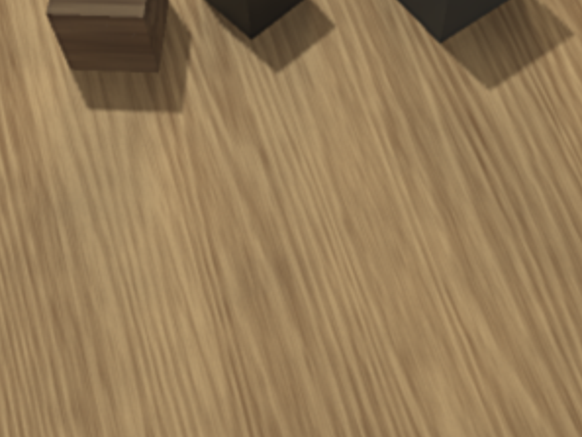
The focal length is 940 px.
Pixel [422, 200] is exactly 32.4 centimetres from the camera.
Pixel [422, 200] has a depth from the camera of 32.4 centimetres.
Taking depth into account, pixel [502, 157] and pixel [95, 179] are 14.5 centimetres apart.
